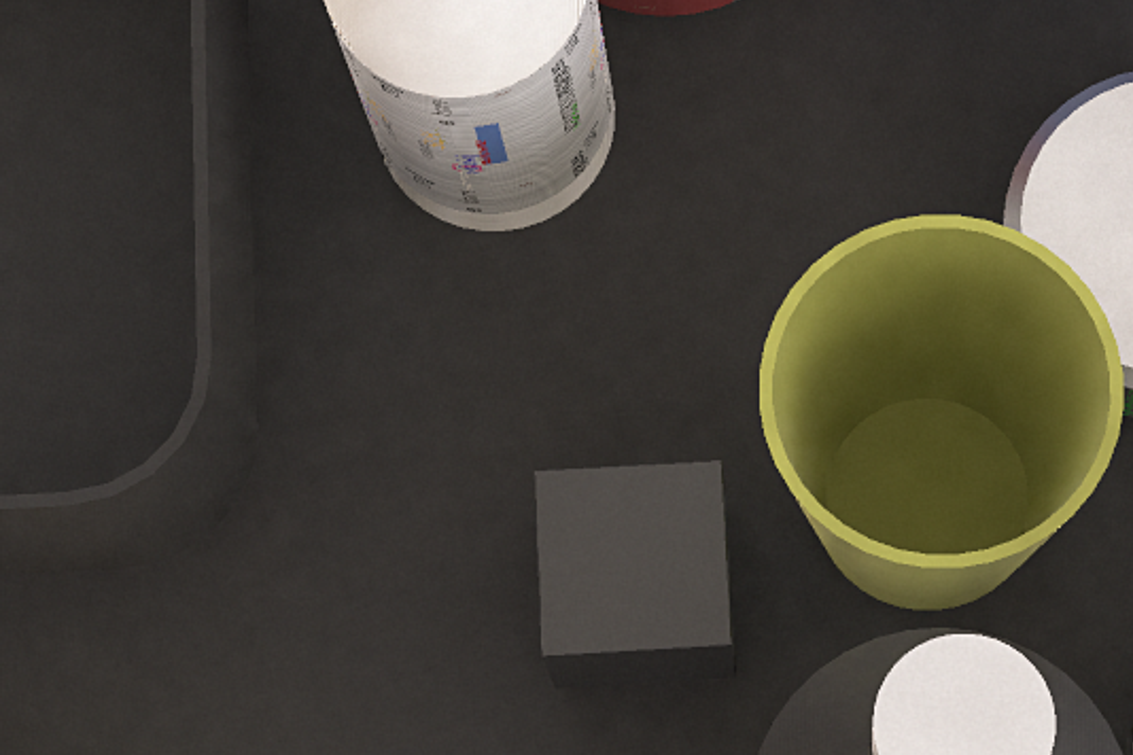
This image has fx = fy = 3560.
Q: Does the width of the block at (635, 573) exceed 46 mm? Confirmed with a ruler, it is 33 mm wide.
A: No.
